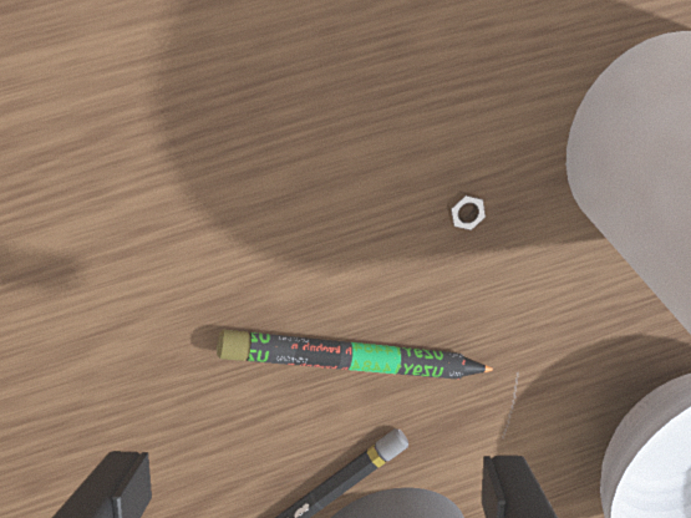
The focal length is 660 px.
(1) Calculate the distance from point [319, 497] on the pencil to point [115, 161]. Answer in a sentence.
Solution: From point [319, 497] on the pencil to point [115, 161] it is 13 cm.
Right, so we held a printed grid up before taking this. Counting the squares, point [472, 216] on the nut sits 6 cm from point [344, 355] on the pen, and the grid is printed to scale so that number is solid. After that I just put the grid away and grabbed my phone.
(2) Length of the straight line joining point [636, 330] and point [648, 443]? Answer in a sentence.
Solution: The distance from point [636, 330] to point [648, 443] is 4 cm.
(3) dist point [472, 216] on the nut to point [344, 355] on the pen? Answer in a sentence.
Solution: Going straight from point [472, 216] on the nut to point [344, 355] on the pen covers 6 cm.
